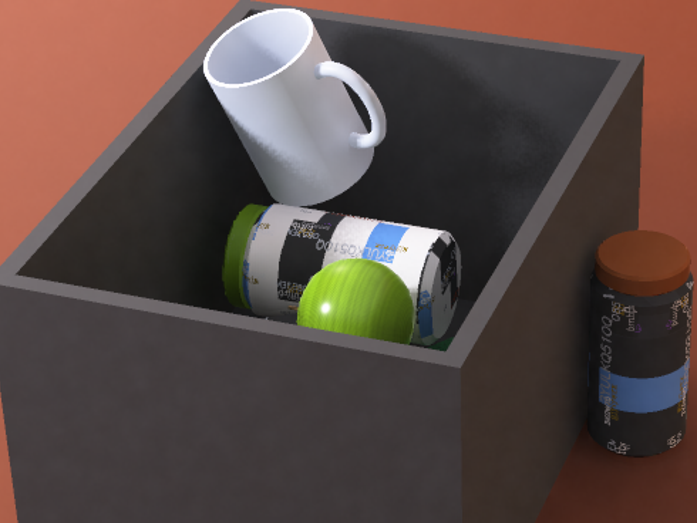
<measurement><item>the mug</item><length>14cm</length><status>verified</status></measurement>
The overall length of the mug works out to 14cm.
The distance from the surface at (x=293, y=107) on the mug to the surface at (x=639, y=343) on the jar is 29cm.
